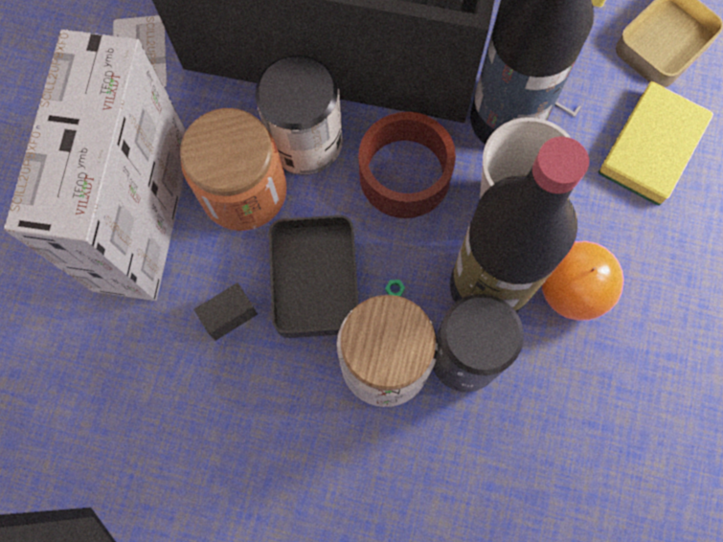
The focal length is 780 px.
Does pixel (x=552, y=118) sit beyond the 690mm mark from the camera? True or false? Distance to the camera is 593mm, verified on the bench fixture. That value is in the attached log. false
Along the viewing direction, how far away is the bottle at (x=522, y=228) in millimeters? around 394mm
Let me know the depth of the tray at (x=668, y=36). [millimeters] around 608mm
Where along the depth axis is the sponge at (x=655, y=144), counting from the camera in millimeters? around 566mm
